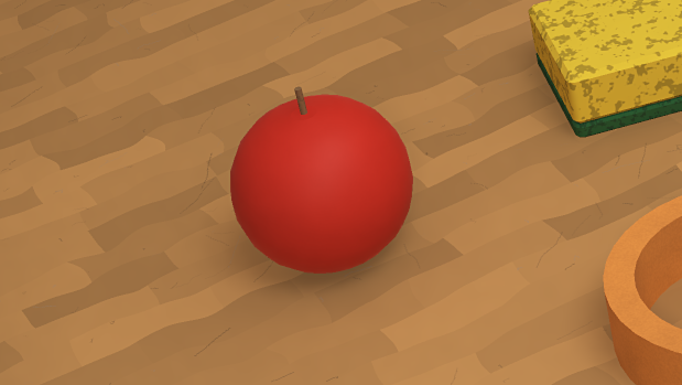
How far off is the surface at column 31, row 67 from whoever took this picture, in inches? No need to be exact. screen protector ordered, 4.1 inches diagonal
38
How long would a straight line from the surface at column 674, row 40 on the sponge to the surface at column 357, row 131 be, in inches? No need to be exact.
5
